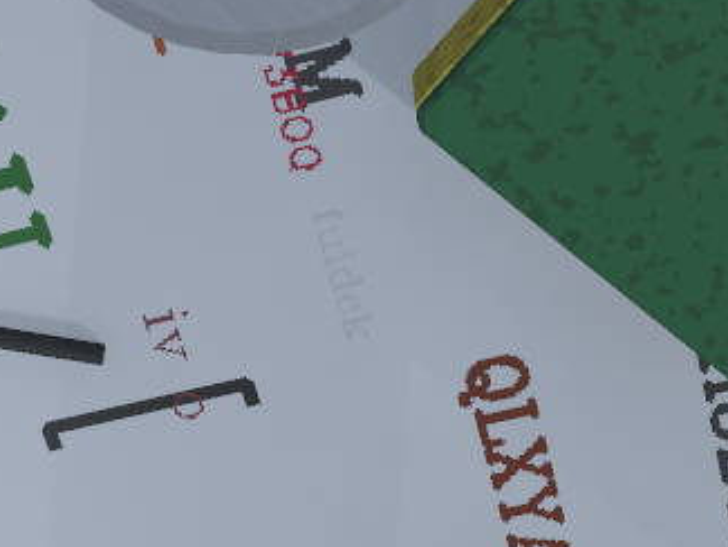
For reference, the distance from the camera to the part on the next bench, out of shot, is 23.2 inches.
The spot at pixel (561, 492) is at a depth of 14.3 inches.
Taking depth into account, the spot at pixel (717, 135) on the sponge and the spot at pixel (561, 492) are 4.2 inches apart.
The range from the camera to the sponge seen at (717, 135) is 11.6 inches.
